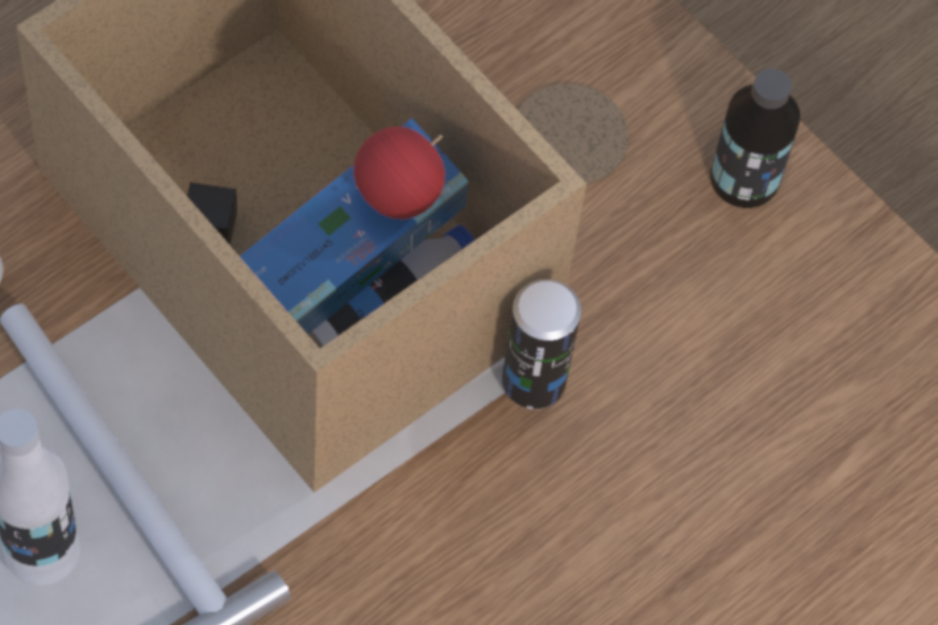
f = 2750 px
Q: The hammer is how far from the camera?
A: 7.2 ft
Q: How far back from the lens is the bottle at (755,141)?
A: 7.3 ft
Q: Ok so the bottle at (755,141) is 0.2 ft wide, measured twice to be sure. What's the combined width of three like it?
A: 0.6 ft
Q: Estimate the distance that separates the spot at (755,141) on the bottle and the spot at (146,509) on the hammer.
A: 2 ft
